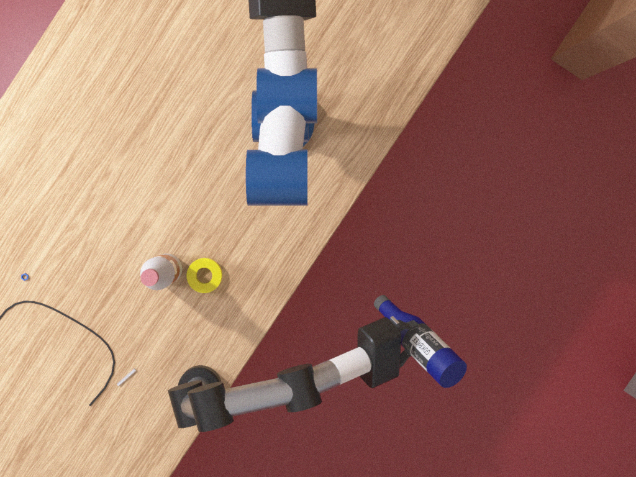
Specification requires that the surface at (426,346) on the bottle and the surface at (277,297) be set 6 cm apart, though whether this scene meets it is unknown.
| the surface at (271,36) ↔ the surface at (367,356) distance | 59 cm |
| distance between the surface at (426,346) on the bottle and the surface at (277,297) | 34 cm |
